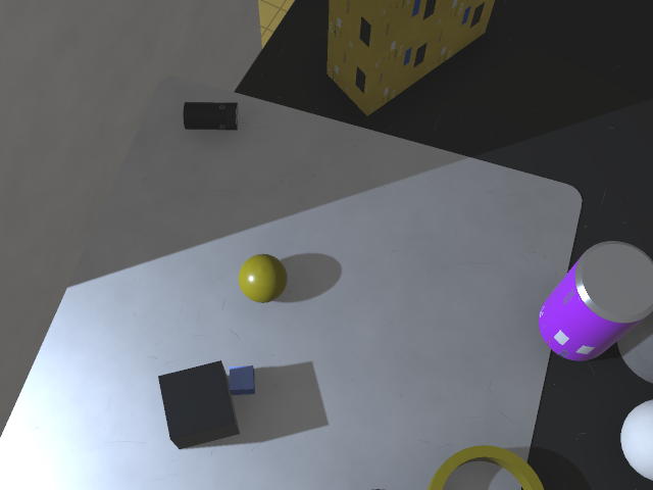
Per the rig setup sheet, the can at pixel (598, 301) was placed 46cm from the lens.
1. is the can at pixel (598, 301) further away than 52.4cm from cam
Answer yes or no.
no
